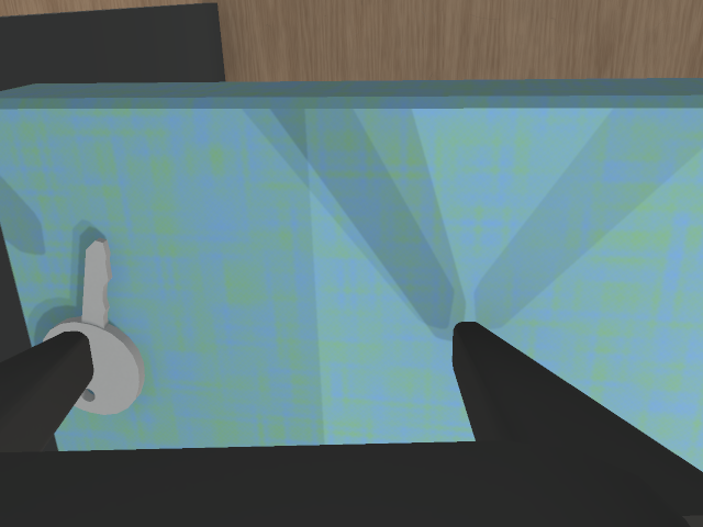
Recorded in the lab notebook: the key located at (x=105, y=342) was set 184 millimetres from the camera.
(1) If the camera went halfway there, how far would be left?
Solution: 92 millimetres
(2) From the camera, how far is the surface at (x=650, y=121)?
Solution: 139 millimetres
